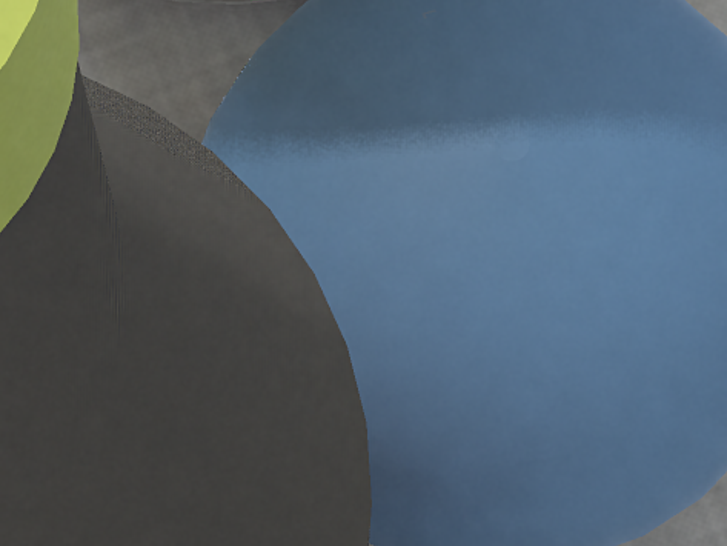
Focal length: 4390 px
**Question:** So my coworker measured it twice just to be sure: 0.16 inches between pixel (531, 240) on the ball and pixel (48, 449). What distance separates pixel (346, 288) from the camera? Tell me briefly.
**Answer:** 14.6 inches or so.

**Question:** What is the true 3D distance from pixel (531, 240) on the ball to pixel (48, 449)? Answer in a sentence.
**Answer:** It looks closer to 5.5 inches, so I'd double-check that 0.16 inches.

